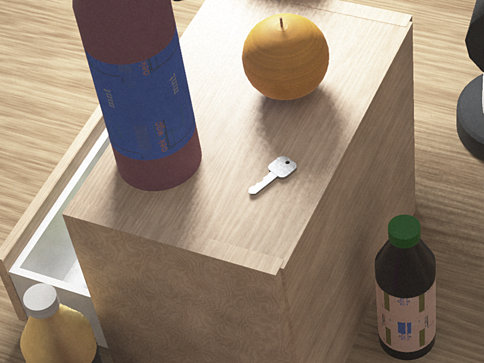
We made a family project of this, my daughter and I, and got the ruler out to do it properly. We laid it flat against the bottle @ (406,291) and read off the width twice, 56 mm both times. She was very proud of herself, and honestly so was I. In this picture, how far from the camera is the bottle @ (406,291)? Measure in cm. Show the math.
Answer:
True size = 5.6 cm (as stated)
Endpoints: (376, 287), (435, 287)
Size in pixels = 435 - 376 = 59 px
Focal length ≈ 1270 px
Distance from the camera = focal length * true size / size in pixels = 1270 * 5.6 / 59 = 120.5 cm
